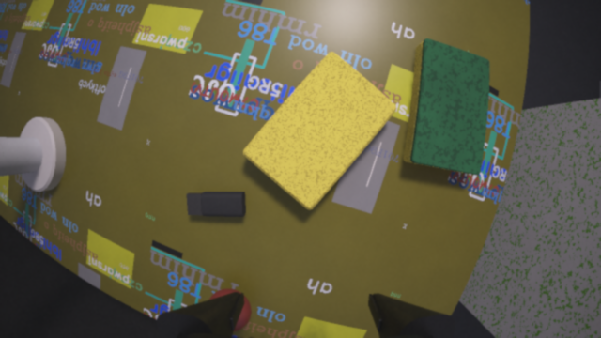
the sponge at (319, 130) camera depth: 22 centimeters
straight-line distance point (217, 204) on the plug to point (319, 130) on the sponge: 10.7 centimeters
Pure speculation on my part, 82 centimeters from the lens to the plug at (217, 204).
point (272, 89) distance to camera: 24.2 centimeters
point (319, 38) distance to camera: 23.9 centimeters
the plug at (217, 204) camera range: 23.4 centimeters
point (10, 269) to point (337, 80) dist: 83.9 centimeters
